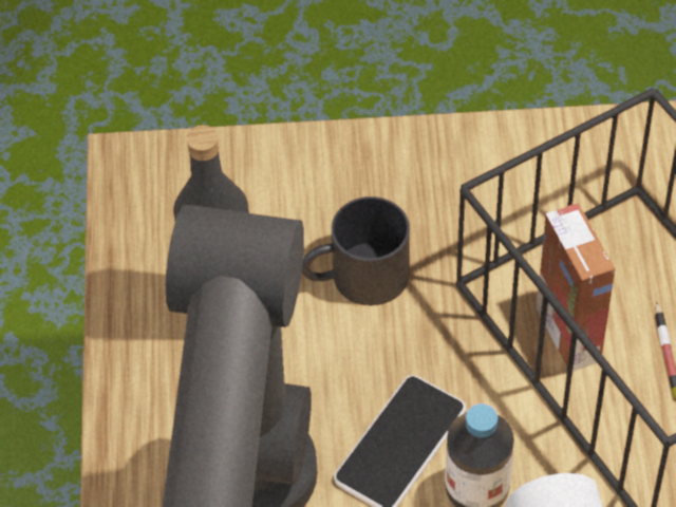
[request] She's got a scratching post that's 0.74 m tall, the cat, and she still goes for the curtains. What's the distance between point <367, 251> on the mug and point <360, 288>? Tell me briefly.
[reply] It comes to 0.07 m.
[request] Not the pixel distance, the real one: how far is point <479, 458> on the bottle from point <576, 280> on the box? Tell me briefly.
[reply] The distance is about 0.21 m.
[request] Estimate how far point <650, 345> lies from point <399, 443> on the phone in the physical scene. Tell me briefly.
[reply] roughly 0.29 m
